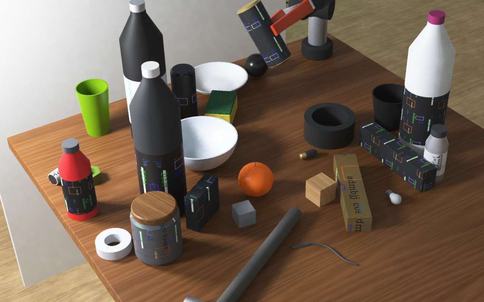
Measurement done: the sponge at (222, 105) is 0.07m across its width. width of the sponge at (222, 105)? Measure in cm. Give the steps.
True size ≈ 7.0 cm (as stated)
There's nothing to calculate: the width is 7.0 cm.
